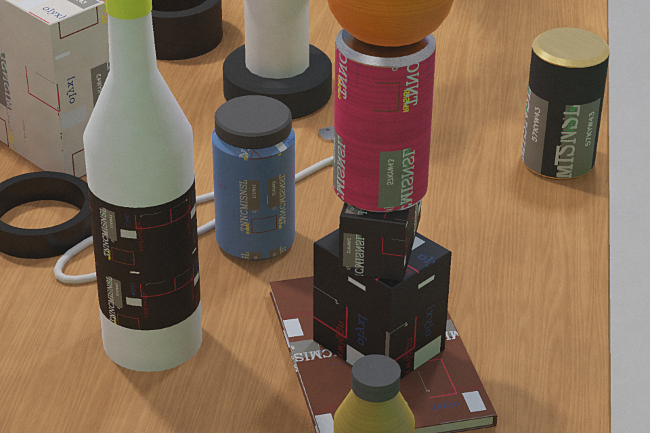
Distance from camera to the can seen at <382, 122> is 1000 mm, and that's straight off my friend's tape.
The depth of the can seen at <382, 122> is 1000 mm.
